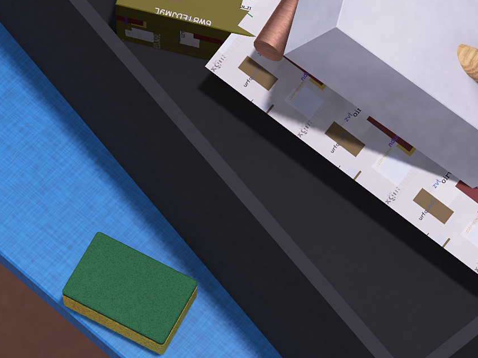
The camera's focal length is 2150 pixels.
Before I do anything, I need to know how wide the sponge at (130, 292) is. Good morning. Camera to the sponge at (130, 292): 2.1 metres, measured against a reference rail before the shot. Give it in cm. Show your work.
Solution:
Distance = 210.0 cm (as stated)
Opposite edges: (111, 328), (148, 256)
Span in the image = sqrt((148 - 111)**2 + (328 - 256)**2) = 81 px
Actual span = distance * span in the image / focal length = 210.0 * 81 / 2150 = 7.9 cm
